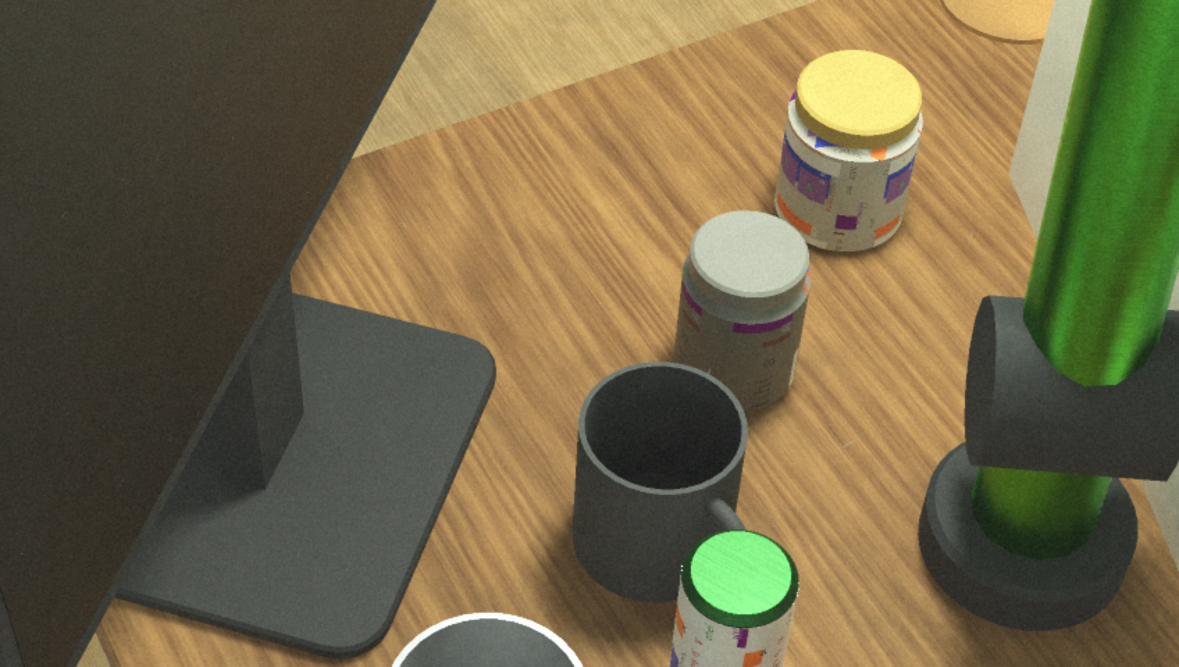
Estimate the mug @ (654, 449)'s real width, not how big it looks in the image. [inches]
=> 3
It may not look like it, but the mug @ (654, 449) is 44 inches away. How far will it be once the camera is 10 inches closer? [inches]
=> 34
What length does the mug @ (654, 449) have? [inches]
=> 5
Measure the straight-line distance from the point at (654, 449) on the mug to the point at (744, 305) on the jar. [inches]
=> 4
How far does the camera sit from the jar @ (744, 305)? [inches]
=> 43
